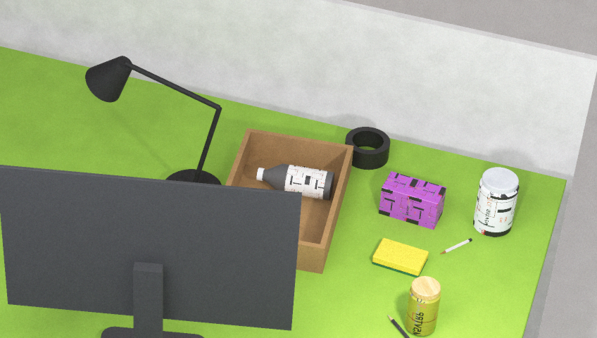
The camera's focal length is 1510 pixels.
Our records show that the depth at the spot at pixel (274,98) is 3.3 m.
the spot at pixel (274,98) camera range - 3.3 m
